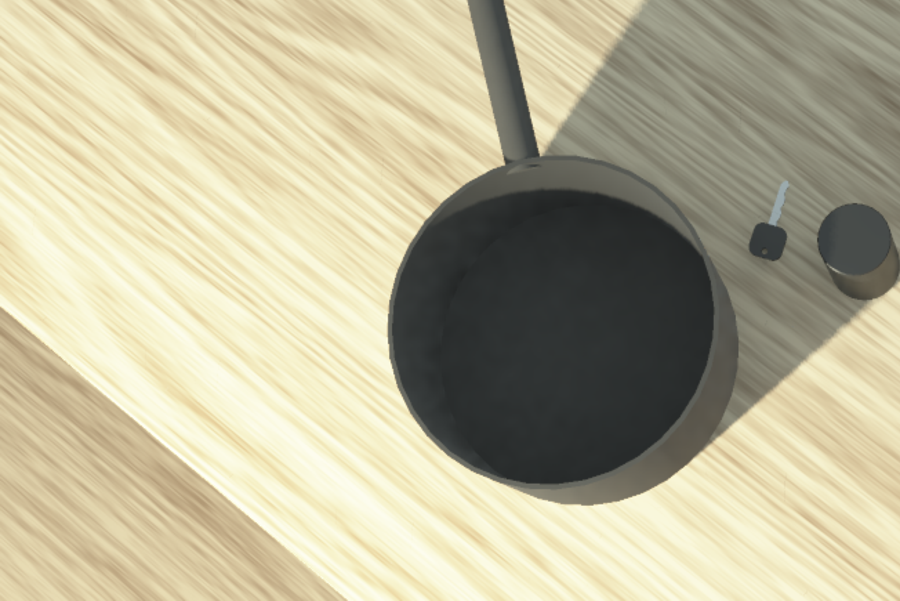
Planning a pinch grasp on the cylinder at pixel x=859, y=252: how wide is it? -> 0.04 m
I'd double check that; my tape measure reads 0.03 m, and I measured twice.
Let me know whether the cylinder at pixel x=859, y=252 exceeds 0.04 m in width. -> no
